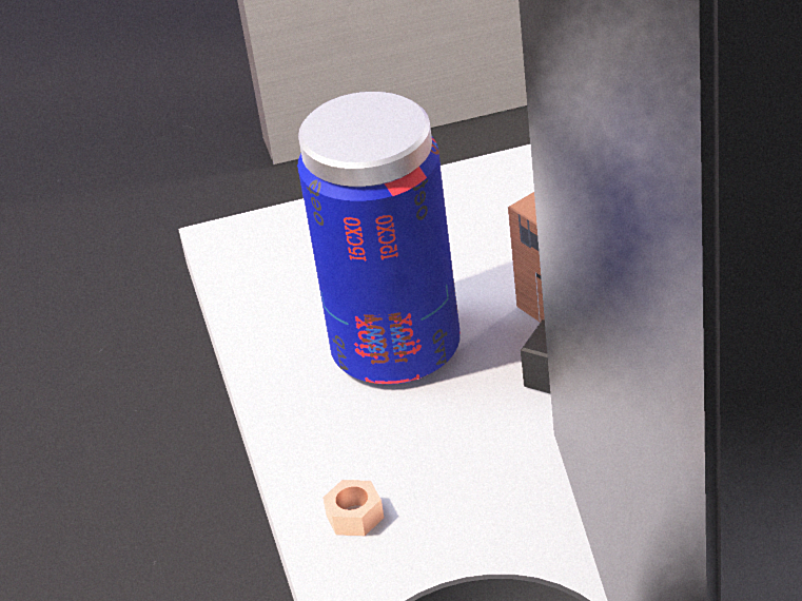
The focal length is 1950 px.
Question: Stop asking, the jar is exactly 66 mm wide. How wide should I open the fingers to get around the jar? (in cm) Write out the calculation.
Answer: True size ≈ 6.6 cm (as stated)
There's nothing to calculate: the width is 6.6 cm.
